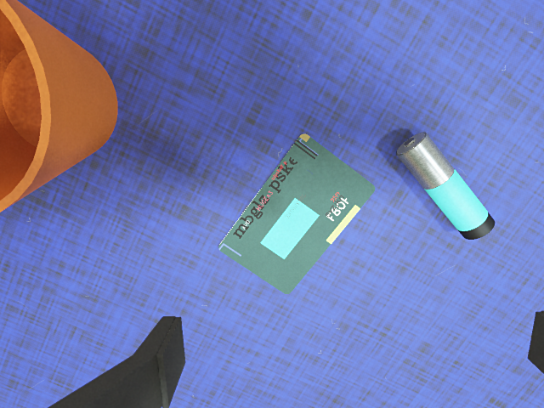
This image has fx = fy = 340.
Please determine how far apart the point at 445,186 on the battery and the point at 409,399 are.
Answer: 15.5 centimetres
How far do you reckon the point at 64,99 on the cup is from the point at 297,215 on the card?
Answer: 12.8 centimetres
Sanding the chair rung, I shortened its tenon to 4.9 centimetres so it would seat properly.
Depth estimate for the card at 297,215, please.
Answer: 20.2 centimetres
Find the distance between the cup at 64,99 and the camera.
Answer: 11.9 centimetres
